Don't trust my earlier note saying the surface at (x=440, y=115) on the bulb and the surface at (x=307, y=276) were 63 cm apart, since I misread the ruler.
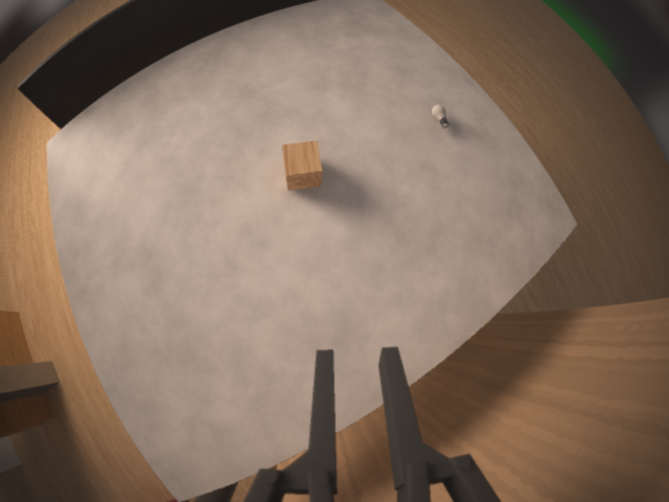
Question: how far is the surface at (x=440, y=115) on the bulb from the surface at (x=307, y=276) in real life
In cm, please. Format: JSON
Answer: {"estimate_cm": 32.1}

